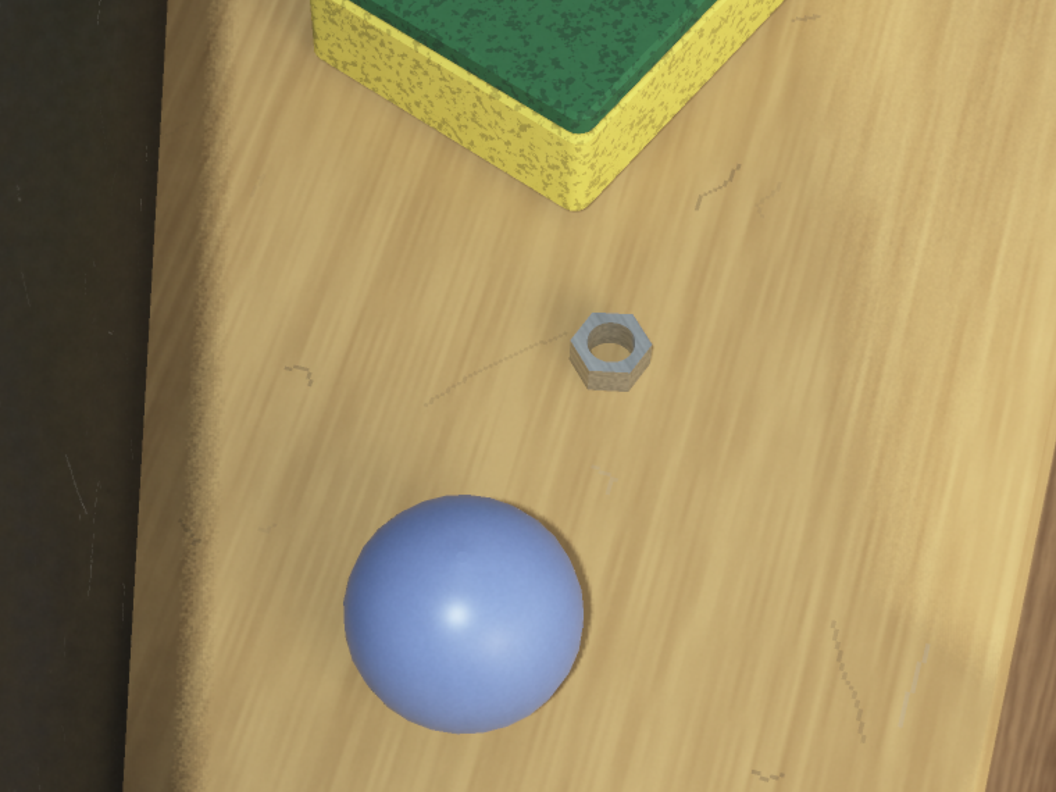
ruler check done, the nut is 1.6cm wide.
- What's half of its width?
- That would be 0.8cm.
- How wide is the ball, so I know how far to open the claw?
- The span of the ball from edge to edge is 4.3cm.
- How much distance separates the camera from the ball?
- The distance from the camera to the ball is 43cm.
